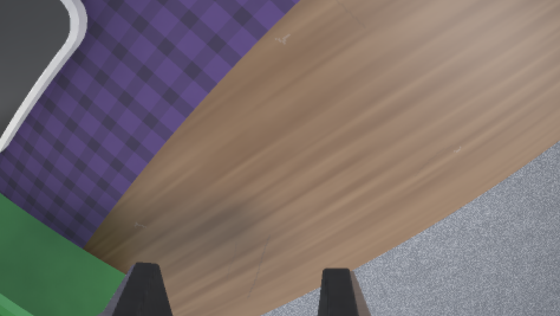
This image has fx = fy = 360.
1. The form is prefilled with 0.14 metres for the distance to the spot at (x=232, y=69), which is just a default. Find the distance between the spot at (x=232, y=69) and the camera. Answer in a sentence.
Along the camera's viewing axis, the spot at (x=232, y=69) is 0.102 metres out.
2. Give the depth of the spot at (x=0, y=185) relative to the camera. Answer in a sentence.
Relative to the camera, the spot at (x=0, y=185) sits at a depth of 0.118 metres.
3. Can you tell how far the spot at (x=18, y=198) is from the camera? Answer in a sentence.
The camera sees the spot at (x=18, y=198) at a depth of 0.12 metres.
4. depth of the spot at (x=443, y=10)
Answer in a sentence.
The distance from the camera to the spot at (x=443, y=10) is 0.093 metres.
